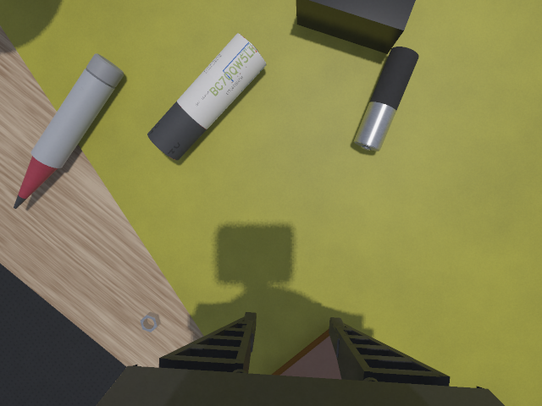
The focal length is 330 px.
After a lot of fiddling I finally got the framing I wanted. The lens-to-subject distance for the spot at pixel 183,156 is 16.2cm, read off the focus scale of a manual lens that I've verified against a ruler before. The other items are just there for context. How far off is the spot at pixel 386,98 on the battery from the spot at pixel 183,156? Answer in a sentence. The Euclidean distance from the spot at pixel 386,98 on the battery to the spot at pixel 183,156 measures 9.7cm.
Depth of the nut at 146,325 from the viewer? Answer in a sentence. The range from the camera to the nut at 146,325 is 17.2cm.
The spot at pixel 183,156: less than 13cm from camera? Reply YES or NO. NO
